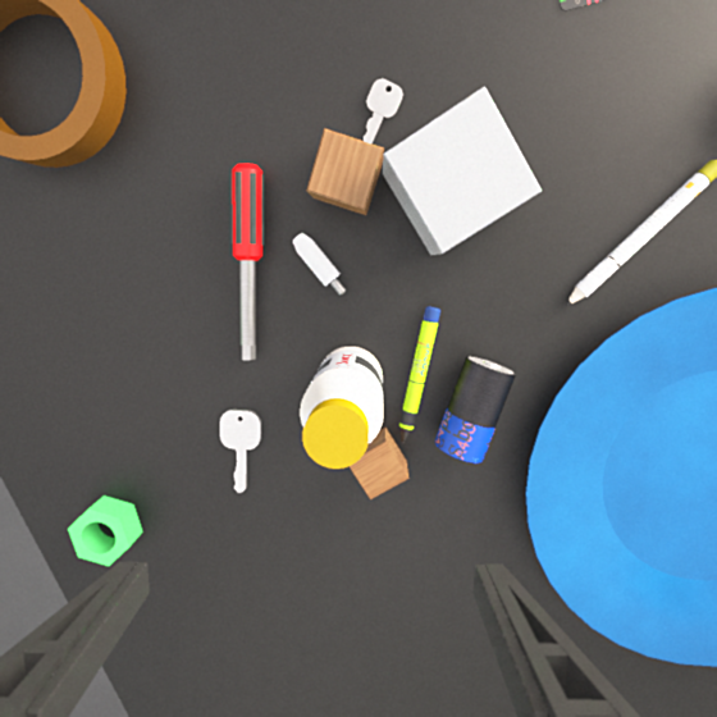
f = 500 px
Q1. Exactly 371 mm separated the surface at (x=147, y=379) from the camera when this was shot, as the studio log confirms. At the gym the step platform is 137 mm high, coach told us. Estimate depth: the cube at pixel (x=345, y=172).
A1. 302 mm

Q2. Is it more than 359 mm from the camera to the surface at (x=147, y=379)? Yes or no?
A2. Yes

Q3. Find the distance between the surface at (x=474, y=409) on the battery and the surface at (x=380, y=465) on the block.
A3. 74 mm

